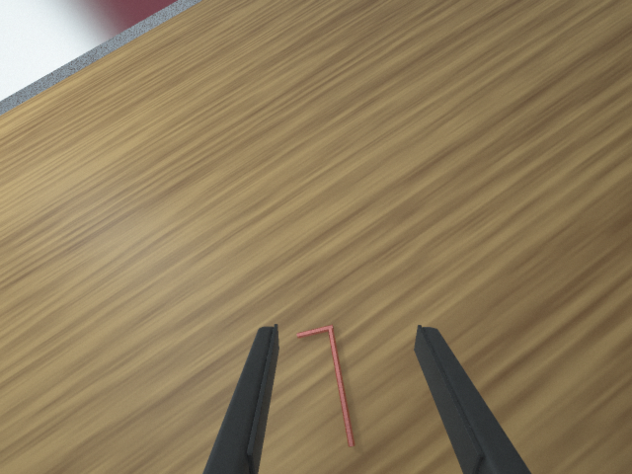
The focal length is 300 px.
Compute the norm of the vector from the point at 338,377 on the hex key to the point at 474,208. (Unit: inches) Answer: 5.1
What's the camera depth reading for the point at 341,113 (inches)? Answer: 10.6
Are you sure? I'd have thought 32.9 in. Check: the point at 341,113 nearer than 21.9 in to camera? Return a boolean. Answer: true
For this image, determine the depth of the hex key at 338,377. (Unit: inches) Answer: 6.1
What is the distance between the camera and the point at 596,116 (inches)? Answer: 7.8
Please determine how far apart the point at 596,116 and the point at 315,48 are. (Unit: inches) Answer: 10.6
